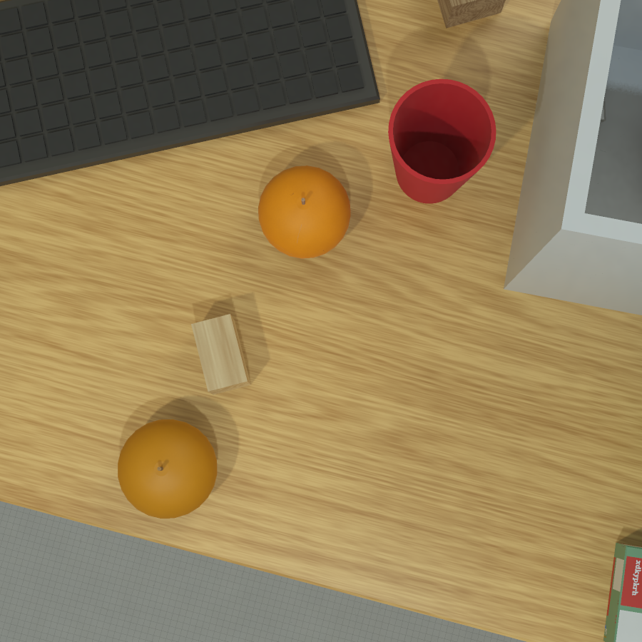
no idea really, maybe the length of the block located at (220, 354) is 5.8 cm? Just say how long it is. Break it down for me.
Distance from the camera ~ 82.7 cm
Endpoints: (212, 319), (229, 389)
Apparent size = sqrt((229 - 212)**2 + (389 - 319)**2) = 72 px
Focal length ~ 1230 px
Actual size = distance from the camera * apparent size / focal length = 82.7 * 72 / 1230 = 4.8 cm
